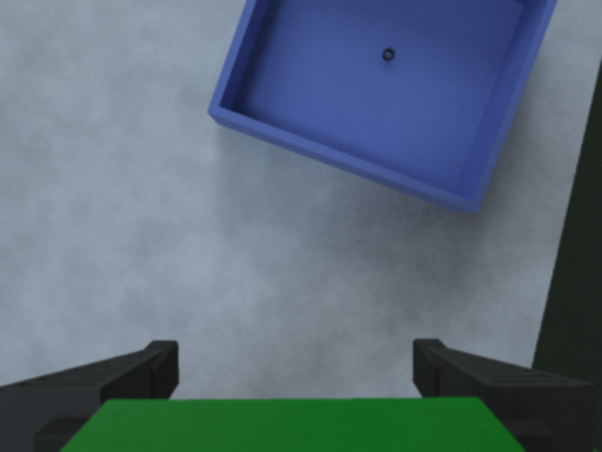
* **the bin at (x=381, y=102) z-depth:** 41.4 cm
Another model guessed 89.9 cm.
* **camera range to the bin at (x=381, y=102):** 41.4 cm
